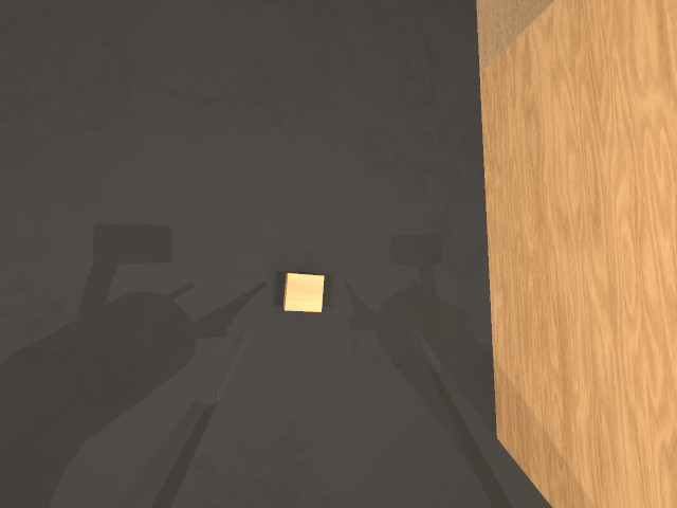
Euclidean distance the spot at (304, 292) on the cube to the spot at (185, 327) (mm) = 143
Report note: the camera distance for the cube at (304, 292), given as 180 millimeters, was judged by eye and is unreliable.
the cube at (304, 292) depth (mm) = 297
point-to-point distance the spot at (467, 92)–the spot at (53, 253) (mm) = 598
